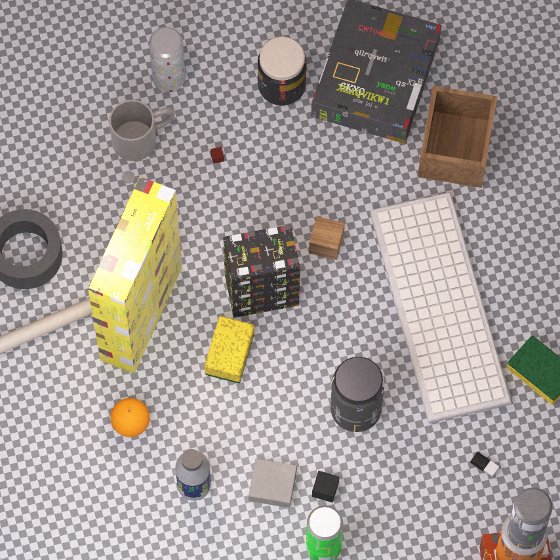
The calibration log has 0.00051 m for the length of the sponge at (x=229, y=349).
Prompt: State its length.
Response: Roughly 0.09 m. The 0.00051 m figure must have the wrong number or unit.

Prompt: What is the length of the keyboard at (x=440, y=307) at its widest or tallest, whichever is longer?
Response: 0.36 m

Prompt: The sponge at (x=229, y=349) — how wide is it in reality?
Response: 0.06 m

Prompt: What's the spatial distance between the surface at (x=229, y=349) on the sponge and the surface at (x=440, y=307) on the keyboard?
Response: 0.33 m

